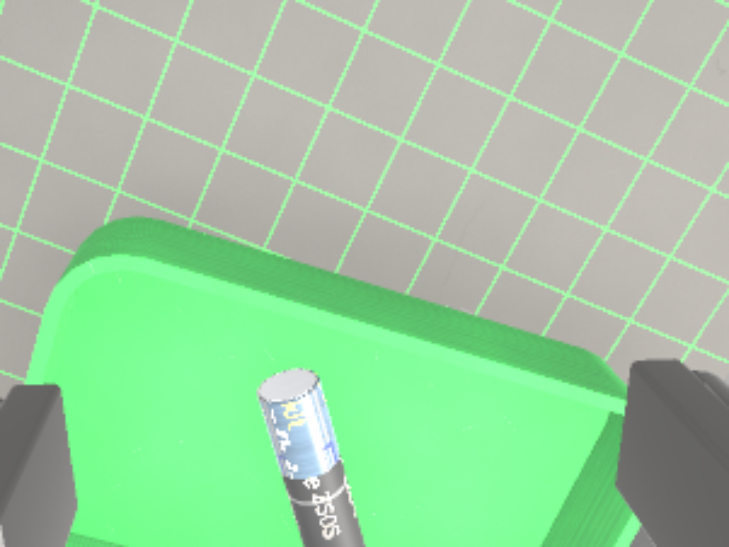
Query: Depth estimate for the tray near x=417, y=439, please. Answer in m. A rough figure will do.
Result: 0.25
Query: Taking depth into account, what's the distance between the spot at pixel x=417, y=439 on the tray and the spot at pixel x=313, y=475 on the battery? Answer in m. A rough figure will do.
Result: 0.04
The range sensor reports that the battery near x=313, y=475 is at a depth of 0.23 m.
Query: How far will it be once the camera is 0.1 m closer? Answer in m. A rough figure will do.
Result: 0.13
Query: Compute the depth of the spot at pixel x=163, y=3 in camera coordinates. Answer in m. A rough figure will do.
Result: 0.2
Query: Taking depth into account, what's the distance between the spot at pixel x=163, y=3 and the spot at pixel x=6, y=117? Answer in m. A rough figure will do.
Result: 0.05
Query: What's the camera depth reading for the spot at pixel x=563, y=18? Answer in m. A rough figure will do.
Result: 0.22
